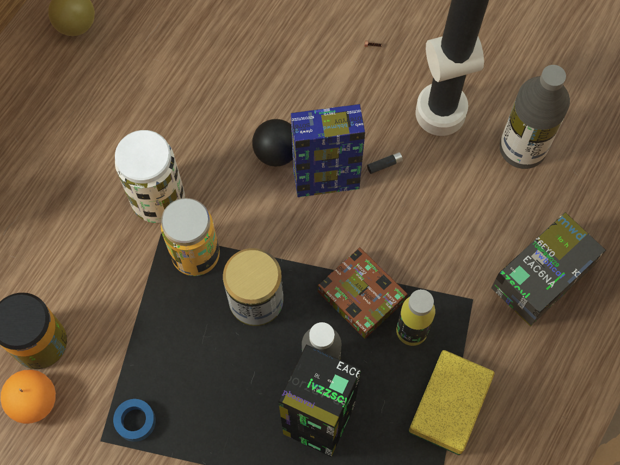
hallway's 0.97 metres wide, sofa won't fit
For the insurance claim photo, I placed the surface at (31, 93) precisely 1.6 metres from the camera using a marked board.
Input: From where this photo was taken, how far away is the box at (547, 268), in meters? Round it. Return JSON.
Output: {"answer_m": 1.4}
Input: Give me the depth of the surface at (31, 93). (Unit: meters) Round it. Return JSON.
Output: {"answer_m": 1.6}
